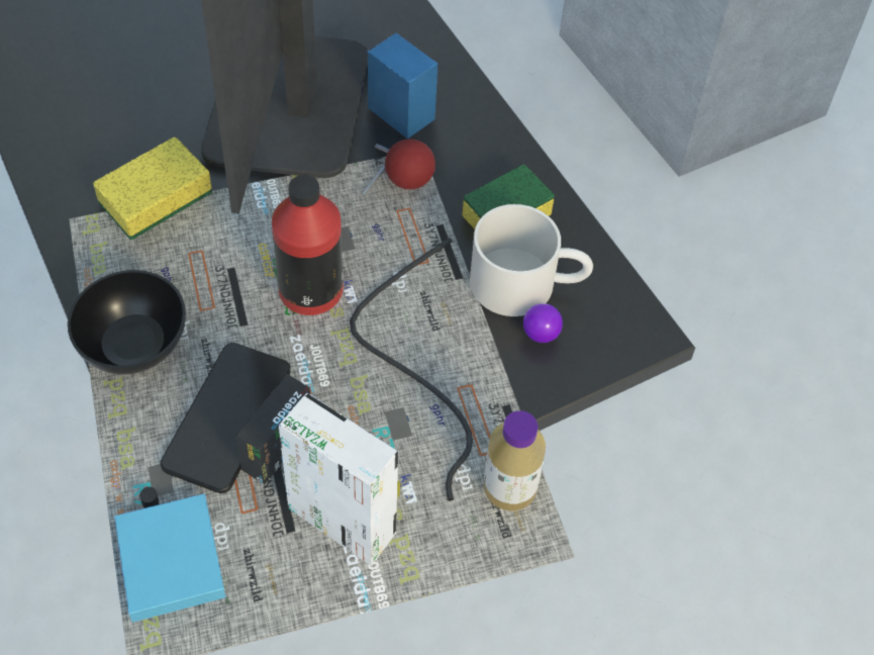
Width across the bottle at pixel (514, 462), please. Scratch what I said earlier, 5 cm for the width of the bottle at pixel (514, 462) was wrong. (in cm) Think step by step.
Depth ≈ 113.1 cm
Edges: (487, 456), (542, 465)
Apparent size = sqrt((542 - 487)^2 + (465 - 456)^2) = 56 px
Focal length ≈ 1270 px
Actual size = depth * apparent size / focal length = 113.1 * 56 / 1270 = 5.0 cm
